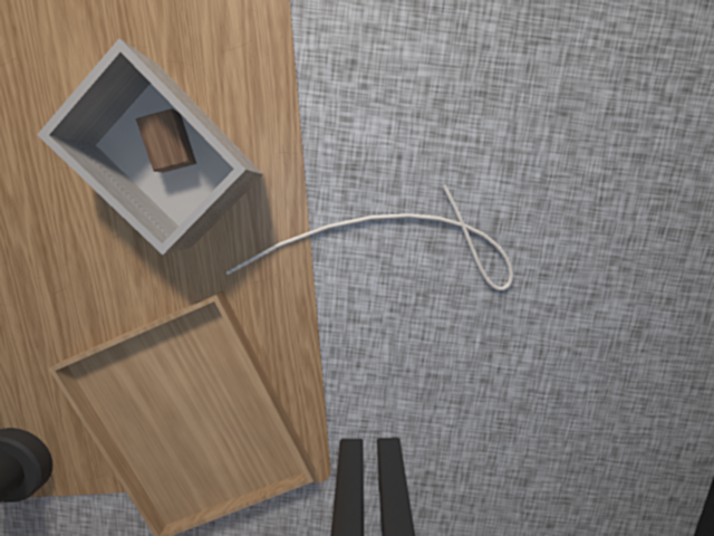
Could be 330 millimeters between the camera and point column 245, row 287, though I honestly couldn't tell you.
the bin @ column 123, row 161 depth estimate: 380 millimeters
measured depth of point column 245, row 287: 407 millimeters
